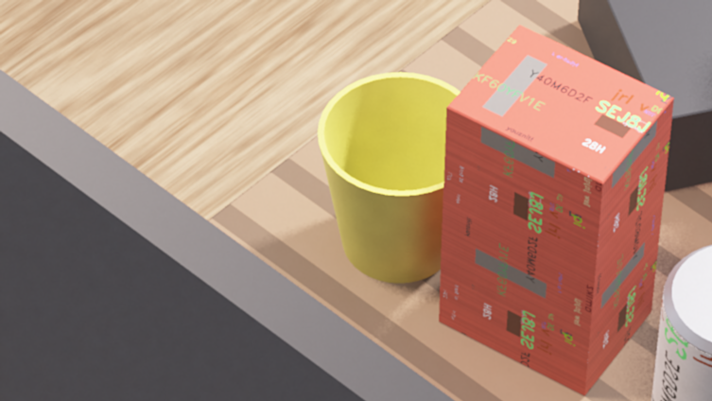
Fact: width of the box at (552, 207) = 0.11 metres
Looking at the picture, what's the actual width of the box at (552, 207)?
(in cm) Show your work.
Real size = 11.0 cm, as given
There's nothing to calculate: the width is 11.0 cm.
